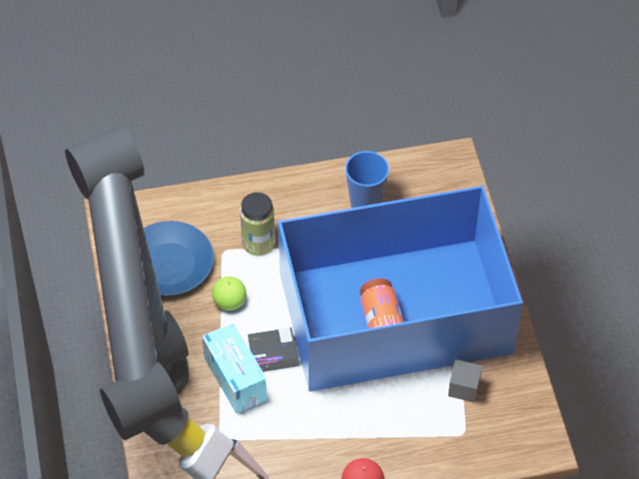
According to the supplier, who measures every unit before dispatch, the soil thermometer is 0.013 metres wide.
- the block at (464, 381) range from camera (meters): 3.2
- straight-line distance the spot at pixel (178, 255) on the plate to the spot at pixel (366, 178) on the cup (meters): 0.4
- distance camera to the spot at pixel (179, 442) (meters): 2.8
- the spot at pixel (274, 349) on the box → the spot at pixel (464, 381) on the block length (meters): 0.3
